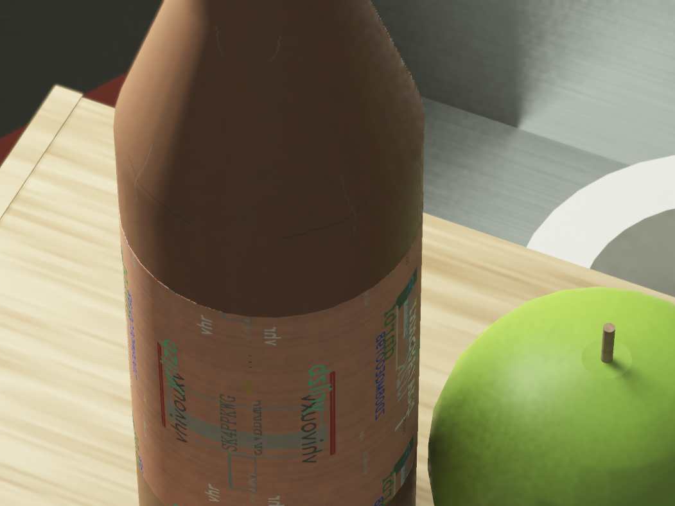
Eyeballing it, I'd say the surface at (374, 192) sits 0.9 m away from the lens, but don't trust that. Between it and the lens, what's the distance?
0.733 m.
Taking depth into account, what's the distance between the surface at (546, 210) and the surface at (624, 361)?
0.289 m.
